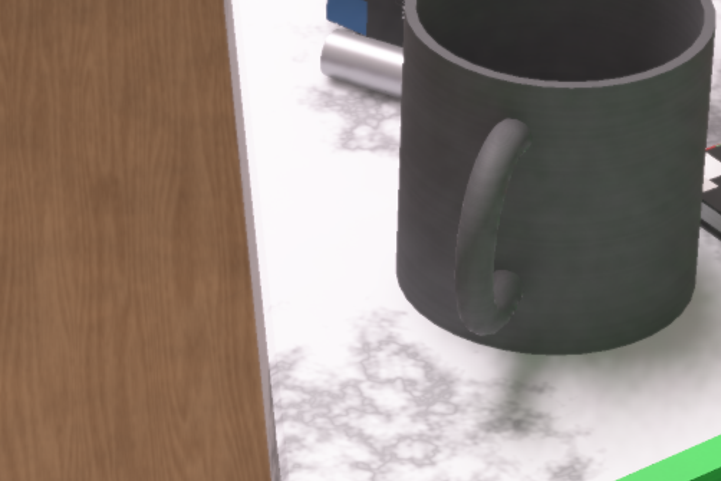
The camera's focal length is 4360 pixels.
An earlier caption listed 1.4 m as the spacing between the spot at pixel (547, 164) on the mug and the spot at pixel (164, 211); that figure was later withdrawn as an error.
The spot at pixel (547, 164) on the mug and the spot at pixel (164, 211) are 1.569 m apart.
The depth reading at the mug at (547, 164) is 1.122 m.
